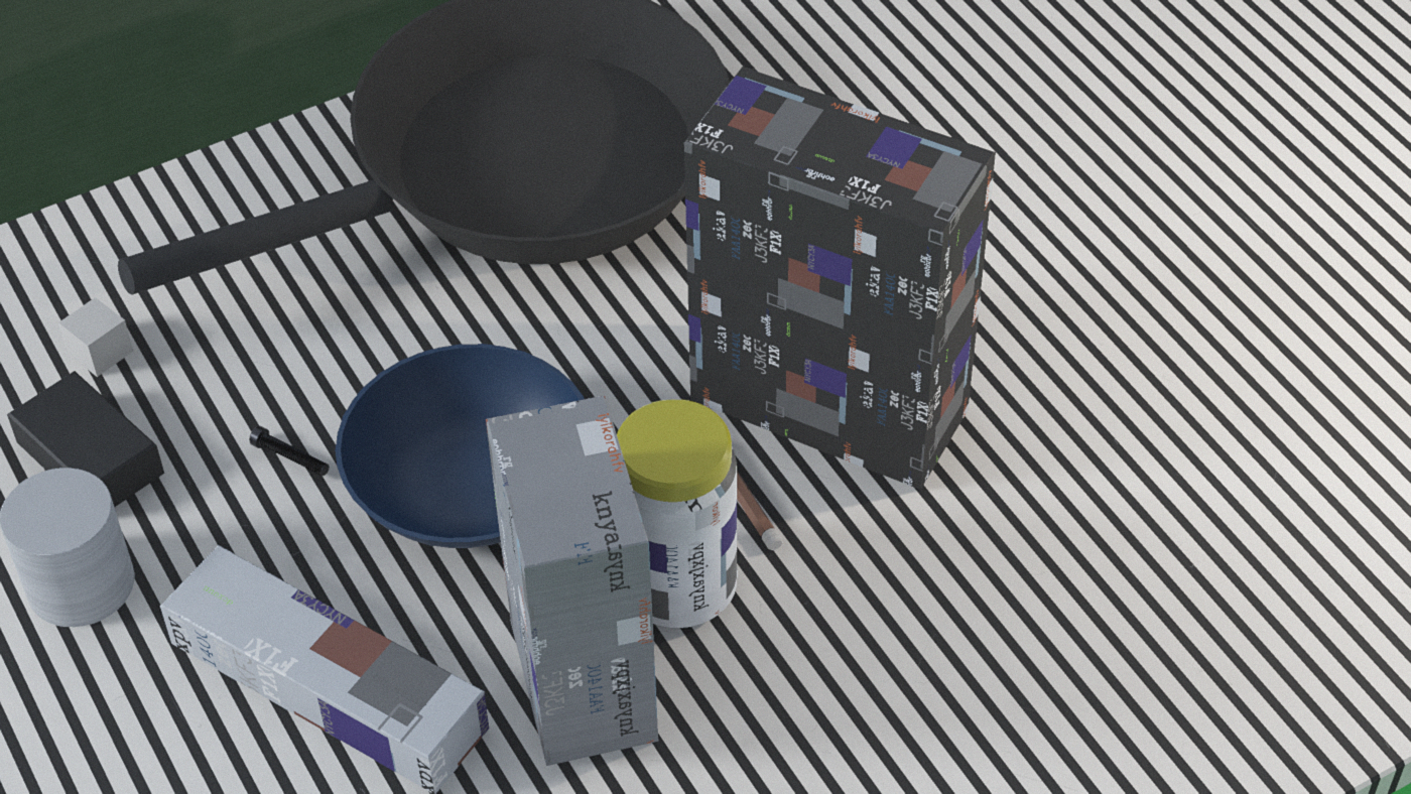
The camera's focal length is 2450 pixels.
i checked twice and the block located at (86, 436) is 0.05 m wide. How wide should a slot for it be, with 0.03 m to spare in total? 0.08 m
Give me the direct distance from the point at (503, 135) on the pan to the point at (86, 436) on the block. 0.38 m
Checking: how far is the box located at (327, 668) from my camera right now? 1.37 m
